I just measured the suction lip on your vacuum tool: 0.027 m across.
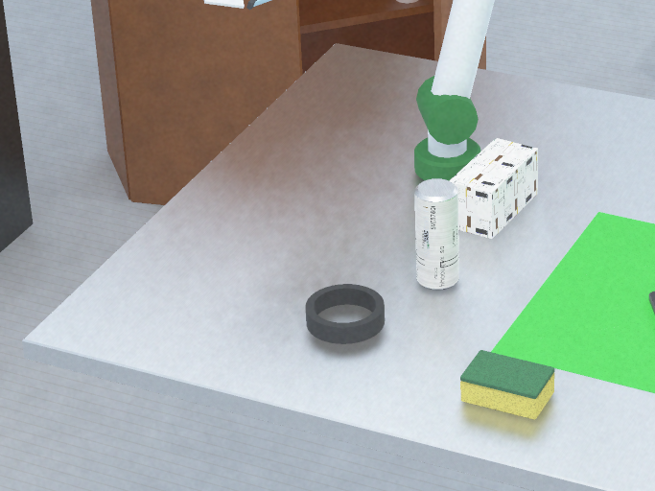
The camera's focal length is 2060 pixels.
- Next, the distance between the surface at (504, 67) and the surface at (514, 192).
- About 1.8 m apart.
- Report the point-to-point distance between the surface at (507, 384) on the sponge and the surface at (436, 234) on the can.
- roughly 0.3 m
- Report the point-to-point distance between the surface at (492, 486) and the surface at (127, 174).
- Roughly 1.1 m in a straight line.
